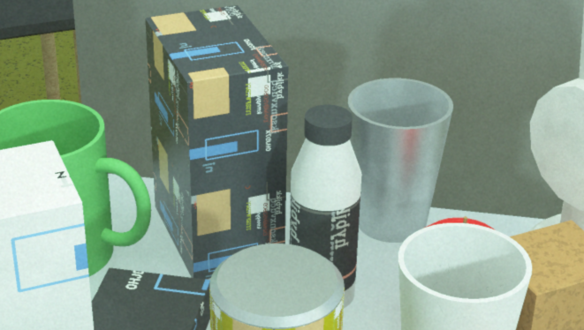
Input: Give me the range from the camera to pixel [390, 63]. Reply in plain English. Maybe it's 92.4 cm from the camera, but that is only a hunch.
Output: Depth: 107.3 cm.
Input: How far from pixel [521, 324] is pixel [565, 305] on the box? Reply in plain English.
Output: roughly 2.8 cm
